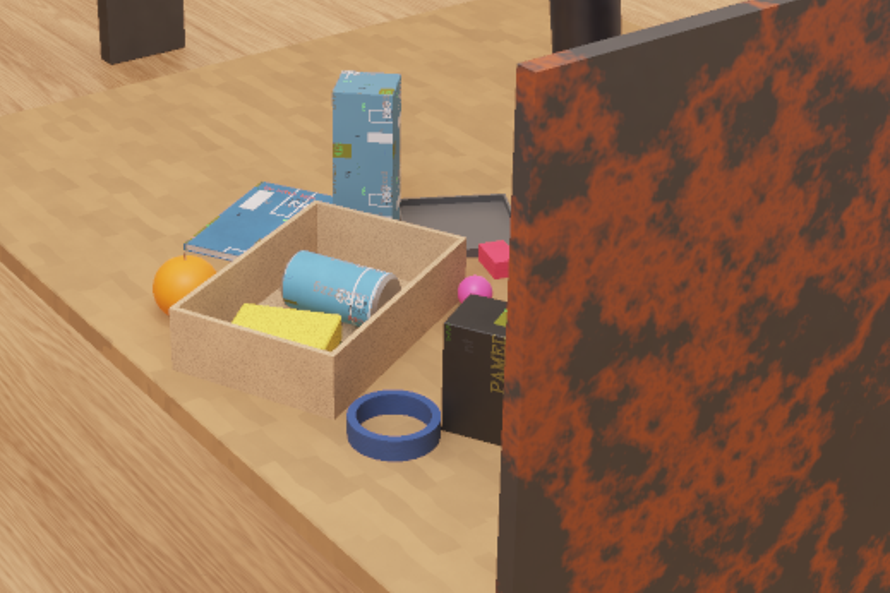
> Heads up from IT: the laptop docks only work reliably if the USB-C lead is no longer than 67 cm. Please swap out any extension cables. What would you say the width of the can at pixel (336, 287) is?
about 6 cm
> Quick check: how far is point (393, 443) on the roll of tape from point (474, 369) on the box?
about 11 cm
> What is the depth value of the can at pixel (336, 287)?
about 190 cm
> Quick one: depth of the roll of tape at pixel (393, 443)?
about 169 cm
